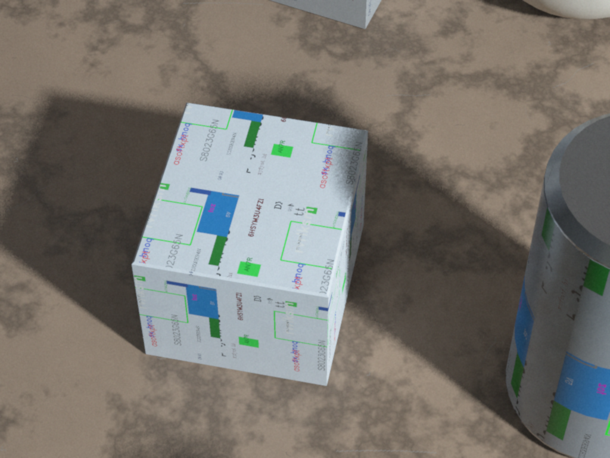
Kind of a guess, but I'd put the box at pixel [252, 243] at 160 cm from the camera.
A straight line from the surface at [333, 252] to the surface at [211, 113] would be 7.8 cm long.
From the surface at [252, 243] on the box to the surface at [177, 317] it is 4.2 cm.
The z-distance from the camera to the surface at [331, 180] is 54.5 cm.
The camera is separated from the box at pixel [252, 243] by 52.8 cm.
